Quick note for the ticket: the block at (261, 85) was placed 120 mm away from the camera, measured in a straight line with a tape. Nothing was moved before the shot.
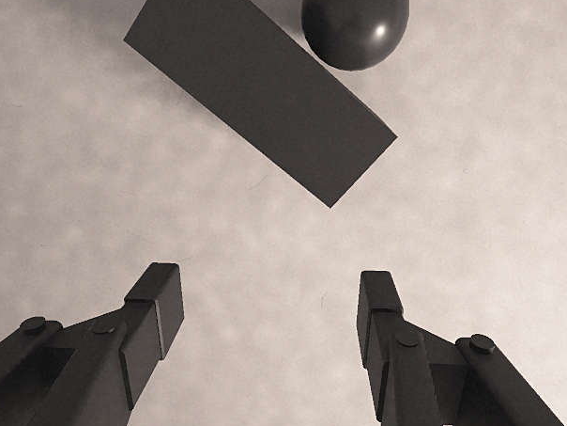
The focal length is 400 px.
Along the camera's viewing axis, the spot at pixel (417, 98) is 157 mm out.
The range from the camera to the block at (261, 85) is 120 mm.
